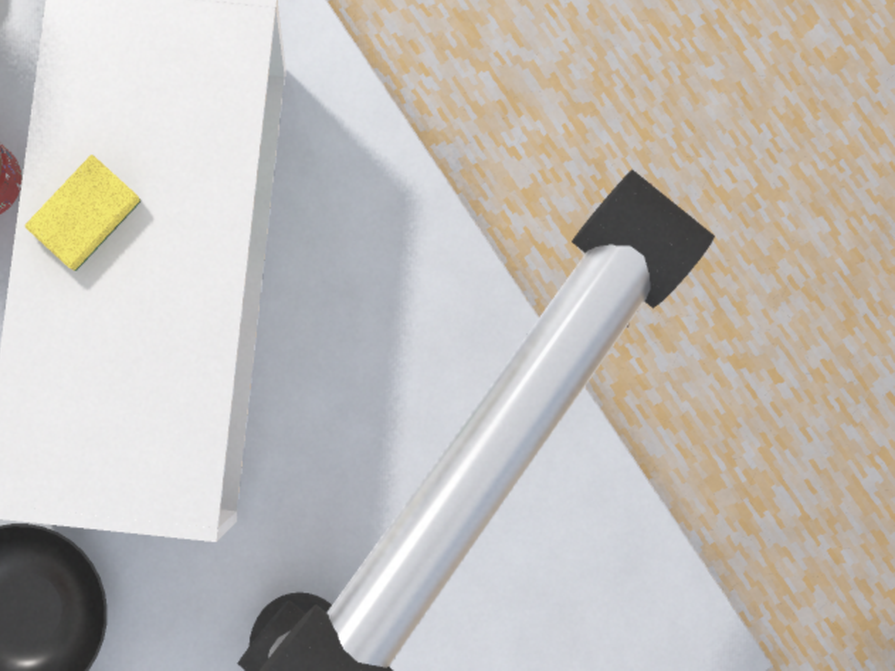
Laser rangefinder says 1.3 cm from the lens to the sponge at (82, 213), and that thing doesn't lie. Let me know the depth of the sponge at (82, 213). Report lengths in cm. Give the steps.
1.3 cm can't be right, so I'll go by the picture.
True size ≈ 5.9 cm
Edges: (58, 190), (108, 236)
Size in the image = √((108 − 58)² + (236 − 190)²) = 68 px
Focal length ≈ 1480 px
Distance from the camera = focal length × true size ÷ size in the image = 1480 × 5.9 ÷ 68 = 128.4 cm
